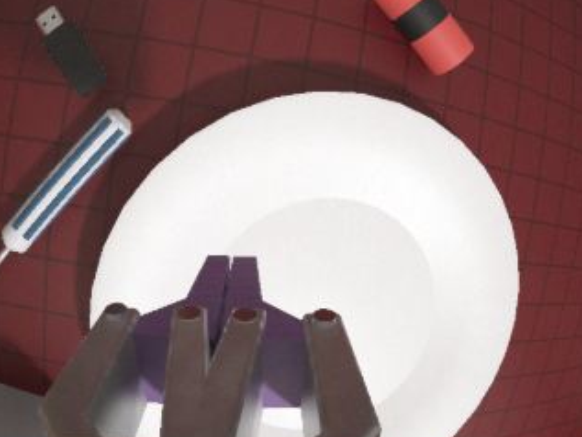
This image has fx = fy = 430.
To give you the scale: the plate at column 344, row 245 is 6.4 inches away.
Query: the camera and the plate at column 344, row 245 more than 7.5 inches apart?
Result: No
